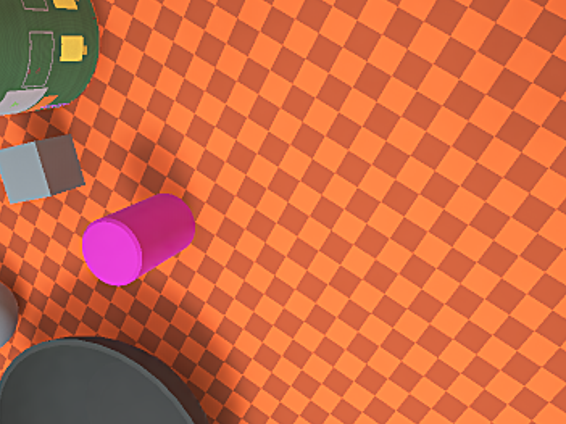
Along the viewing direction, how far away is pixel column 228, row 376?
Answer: about 29.6 centimetres
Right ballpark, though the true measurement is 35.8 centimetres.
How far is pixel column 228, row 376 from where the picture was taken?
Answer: 35.8 centimetres
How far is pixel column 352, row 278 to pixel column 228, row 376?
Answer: about 10.2 centimetres
